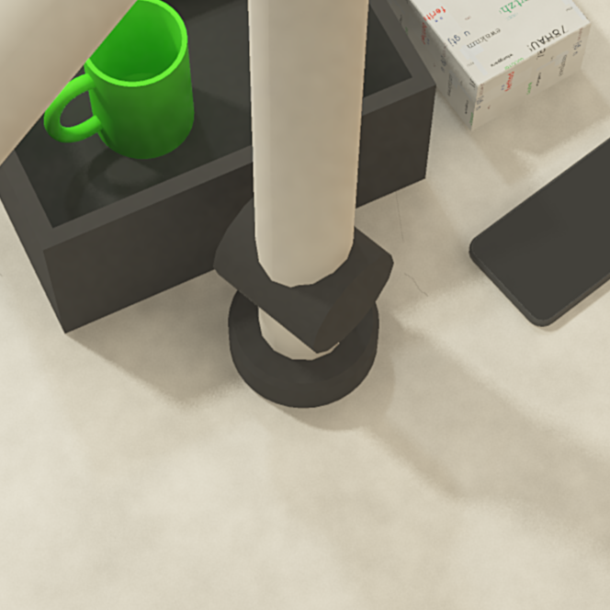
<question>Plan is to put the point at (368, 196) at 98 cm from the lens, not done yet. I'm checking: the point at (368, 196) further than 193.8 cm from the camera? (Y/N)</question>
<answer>N.</answer>
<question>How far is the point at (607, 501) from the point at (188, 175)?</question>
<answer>32.7 cm.</answer>
